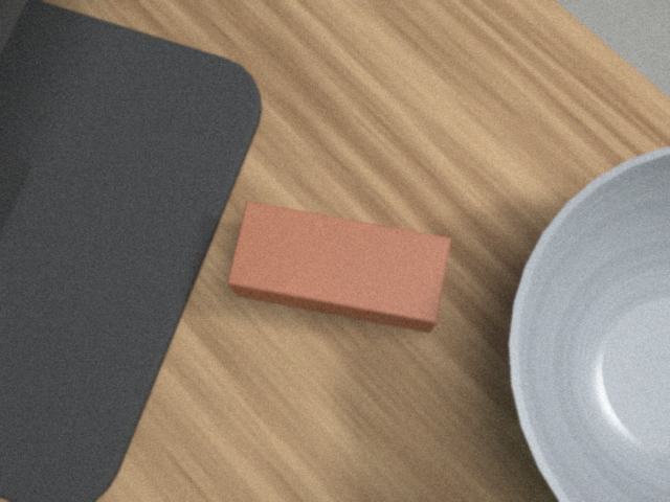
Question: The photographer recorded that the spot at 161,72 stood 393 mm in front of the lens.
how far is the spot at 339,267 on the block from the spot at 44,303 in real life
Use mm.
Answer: 148

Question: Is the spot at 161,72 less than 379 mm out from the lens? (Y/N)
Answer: N

